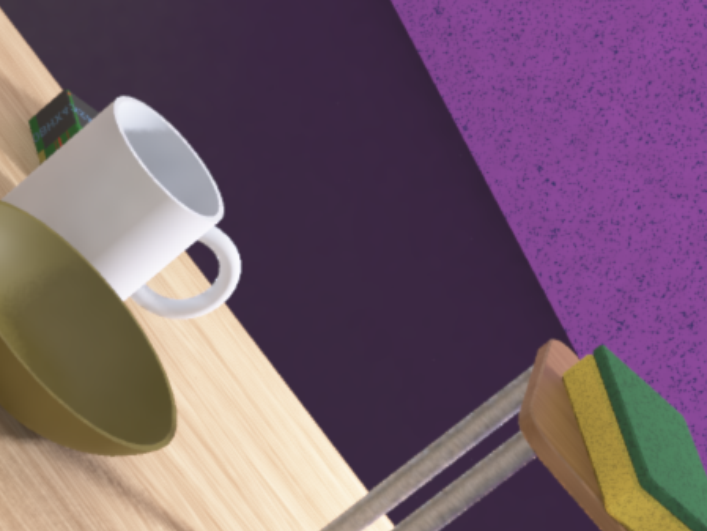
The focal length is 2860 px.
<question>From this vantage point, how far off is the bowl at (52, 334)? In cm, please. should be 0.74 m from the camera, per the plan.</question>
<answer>131.4 centimetres</answer>
